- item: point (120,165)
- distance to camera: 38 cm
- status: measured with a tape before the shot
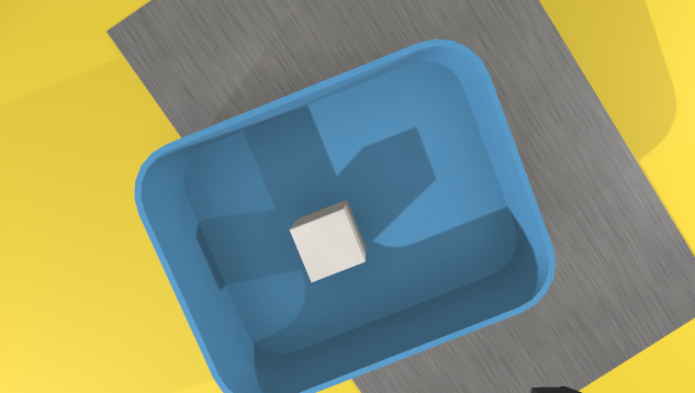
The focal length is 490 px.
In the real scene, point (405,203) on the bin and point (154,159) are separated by 17.6 cm, point to point.
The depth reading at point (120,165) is 38 cm.
